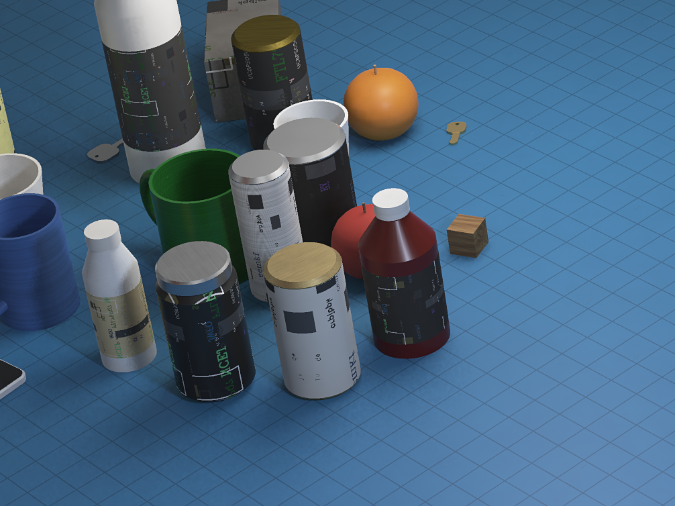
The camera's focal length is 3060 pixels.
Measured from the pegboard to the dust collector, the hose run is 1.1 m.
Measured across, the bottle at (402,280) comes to 0.07 m.
